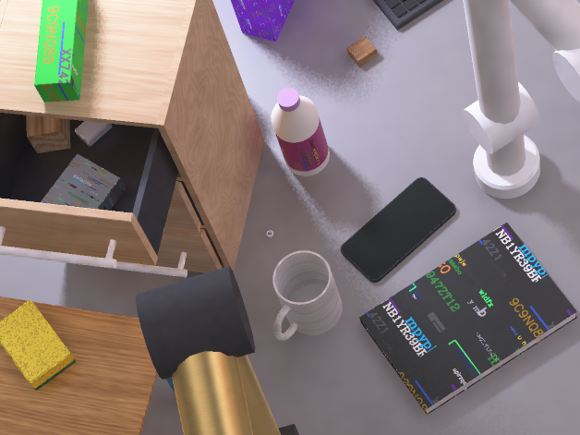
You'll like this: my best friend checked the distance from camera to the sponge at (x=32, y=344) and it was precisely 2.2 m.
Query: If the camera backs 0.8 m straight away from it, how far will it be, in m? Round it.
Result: 3
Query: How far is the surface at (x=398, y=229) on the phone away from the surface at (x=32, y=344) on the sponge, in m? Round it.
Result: 0.6
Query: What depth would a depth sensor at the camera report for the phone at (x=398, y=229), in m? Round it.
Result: 2.5
